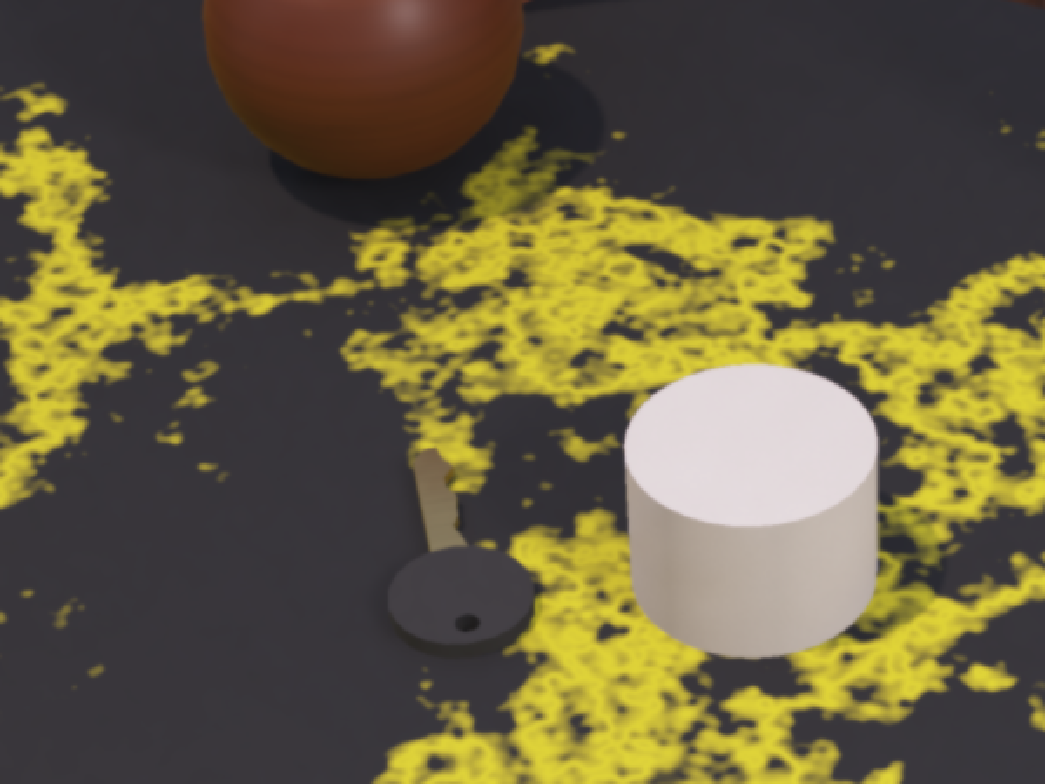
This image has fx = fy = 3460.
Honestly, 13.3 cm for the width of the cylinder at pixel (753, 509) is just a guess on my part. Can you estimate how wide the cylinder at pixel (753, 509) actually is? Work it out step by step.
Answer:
Distance ~ 52.2 cm
Opposite edges: (629, 510), (876, 510)
Apparent span = 876 - 629 = 247 px
Real span = distance * apparent span / focal length = 52.2 * 247 / 3460 = 3.7 cm
